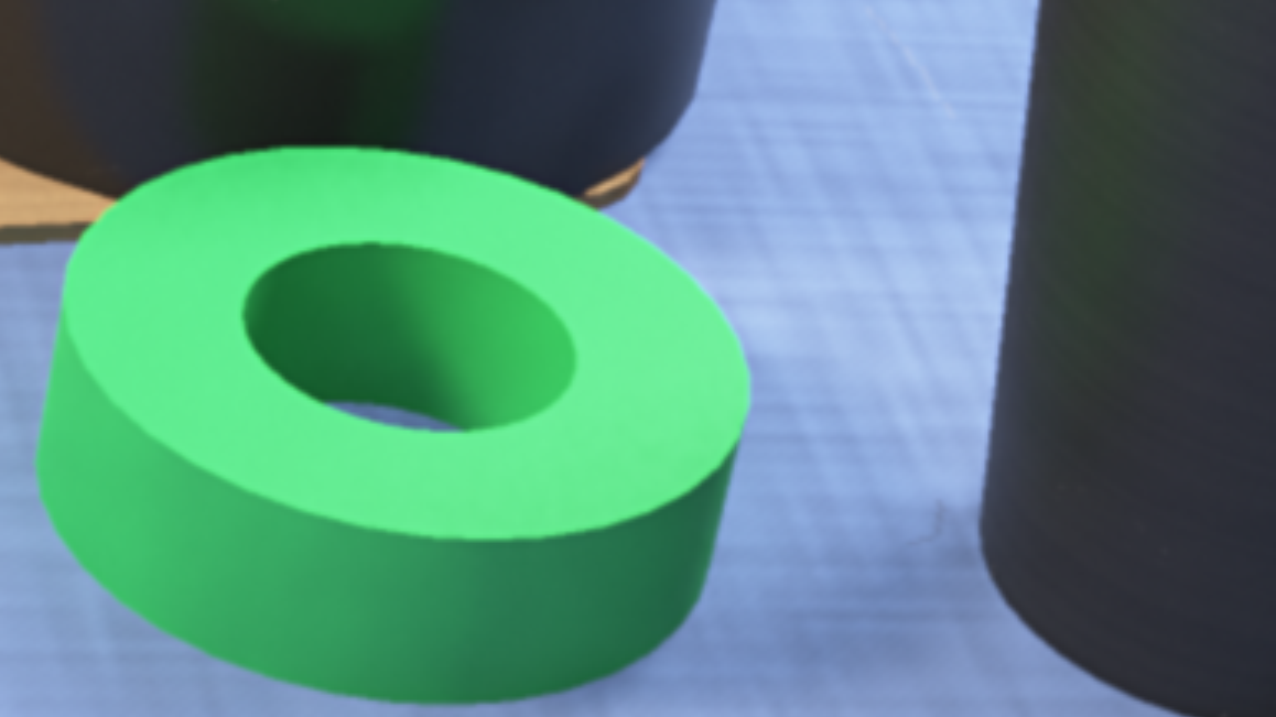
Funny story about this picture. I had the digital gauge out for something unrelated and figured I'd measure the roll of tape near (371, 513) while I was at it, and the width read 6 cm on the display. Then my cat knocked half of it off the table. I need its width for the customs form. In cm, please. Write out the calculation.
Physical size ≈ 6.0 cm (given)
There's nothing to calculate: the width is 6.0 cm.
